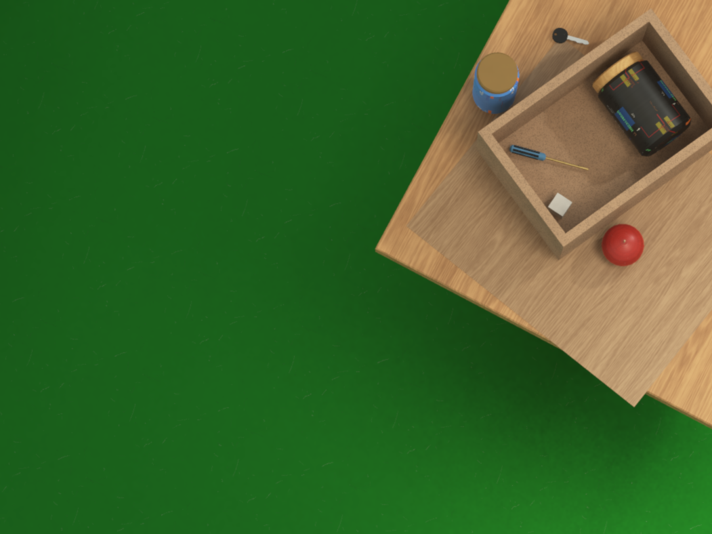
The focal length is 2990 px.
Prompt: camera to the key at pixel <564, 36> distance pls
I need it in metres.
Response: 4.3

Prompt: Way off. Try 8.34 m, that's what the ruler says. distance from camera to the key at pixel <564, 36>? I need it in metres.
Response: 8.34

